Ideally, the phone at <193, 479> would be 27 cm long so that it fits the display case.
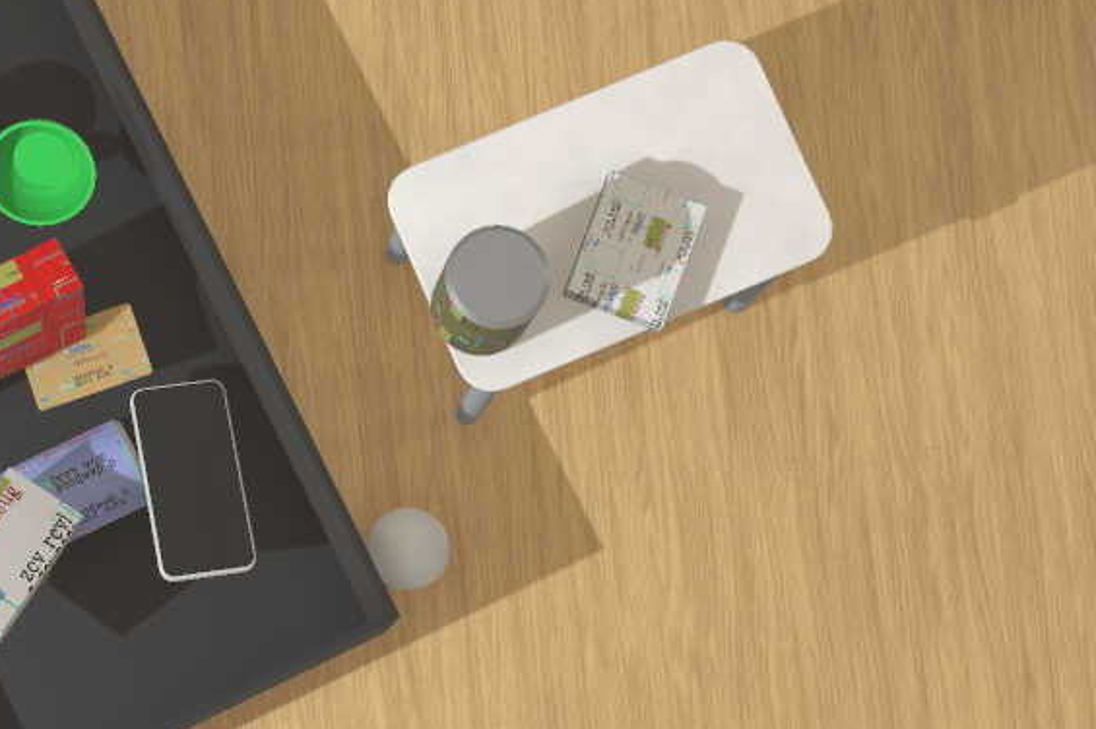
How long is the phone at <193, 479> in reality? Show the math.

Distance from the camera ≈ 235.7 cm
Opposite edges: (176, 384), (209, 575)
Size in pixels = √((209 - 176)² + (575 - 384)²) = 194 px
Focal length ≈ 3330 px
Real size = distance from the camera · size in pixels / focal length = 235.7 · 194 / 3330 = 13.7 cm
